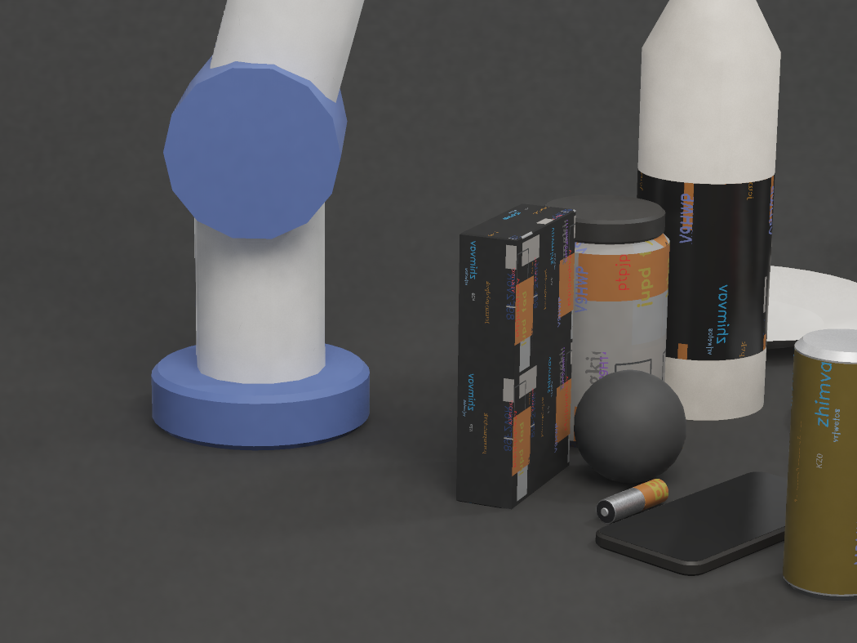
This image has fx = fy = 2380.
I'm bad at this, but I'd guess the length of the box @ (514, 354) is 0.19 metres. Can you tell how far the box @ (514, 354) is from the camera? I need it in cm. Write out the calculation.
Physical size ≈ 17.5 cm
Opposite edges: (512, 508), (518, 206)
Size in the image = √((518 − 512)² + (508 − 206)²) = 302 px
Distance = focal length × physical size ÷ size in the image = 2380 × 17.5 ÷ 302 = 137.9 cm
